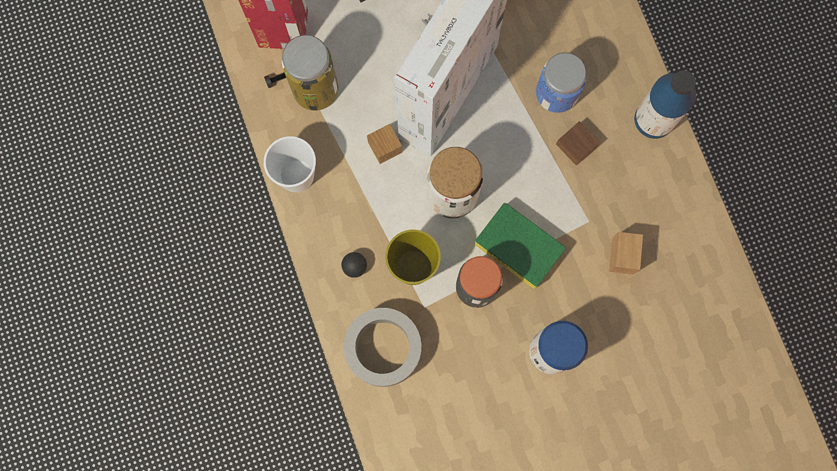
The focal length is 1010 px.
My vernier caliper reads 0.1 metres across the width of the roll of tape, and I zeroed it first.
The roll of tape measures 0.1 metres across.
